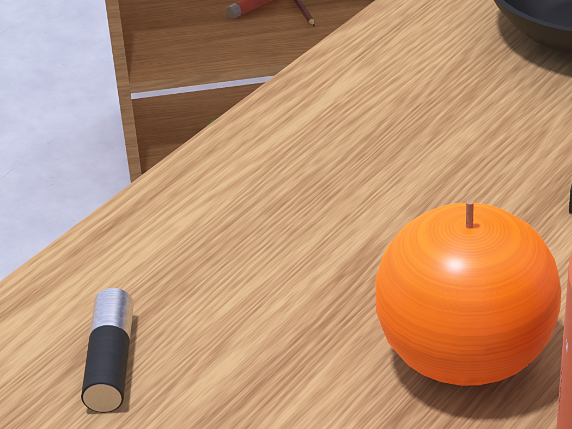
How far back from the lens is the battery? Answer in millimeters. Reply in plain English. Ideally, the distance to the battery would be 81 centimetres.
The distance from the camera to the battery is 539 millimetres.

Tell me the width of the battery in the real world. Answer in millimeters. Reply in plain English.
Edge to edge, the battery spans 14 millimetres.

